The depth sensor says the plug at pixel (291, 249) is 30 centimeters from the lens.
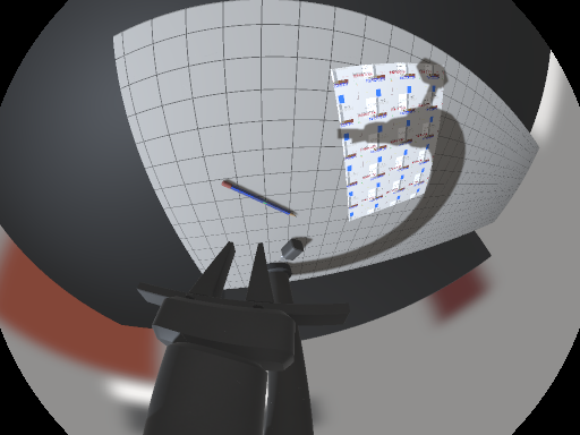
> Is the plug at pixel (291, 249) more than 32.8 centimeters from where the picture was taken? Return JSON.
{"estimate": false}
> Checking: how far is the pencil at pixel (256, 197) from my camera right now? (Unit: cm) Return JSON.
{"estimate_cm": 23.2}
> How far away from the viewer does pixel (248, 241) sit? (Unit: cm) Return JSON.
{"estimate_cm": 29.9}
